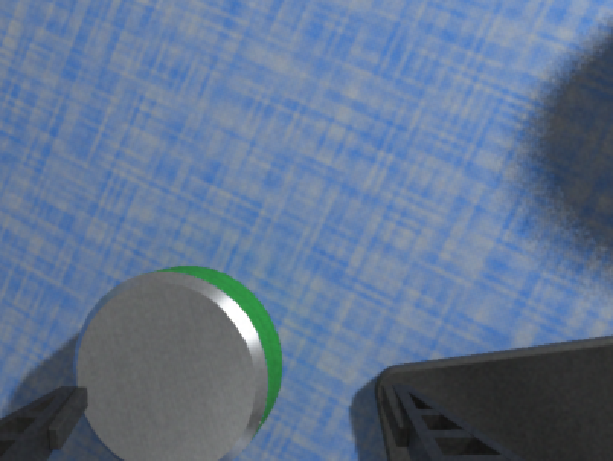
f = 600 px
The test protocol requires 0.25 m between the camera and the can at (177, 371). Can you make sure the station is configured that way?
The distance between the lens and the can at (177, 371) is 0.24 m.
